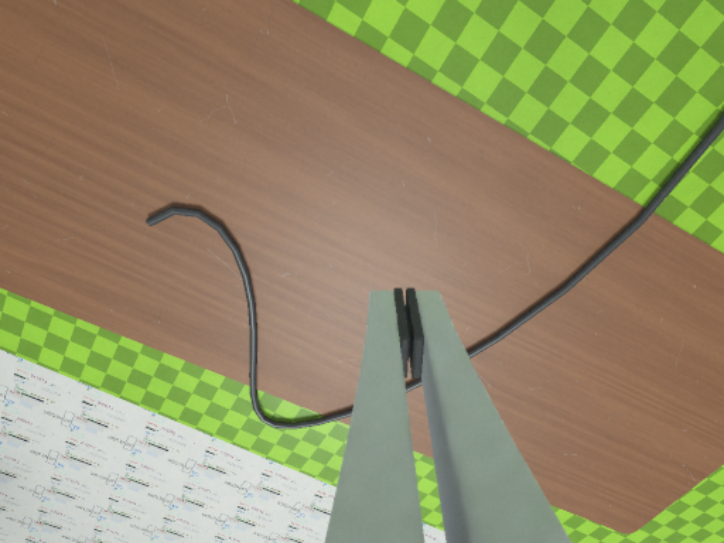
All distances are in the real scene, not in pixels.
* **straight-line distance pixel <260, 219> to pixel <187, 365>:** 135 mm
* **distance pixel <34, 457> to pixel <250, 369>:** 1924 mm
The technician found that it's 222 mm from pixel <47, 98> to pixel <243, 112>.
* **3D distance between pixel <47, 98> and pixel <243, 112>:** 222 mm
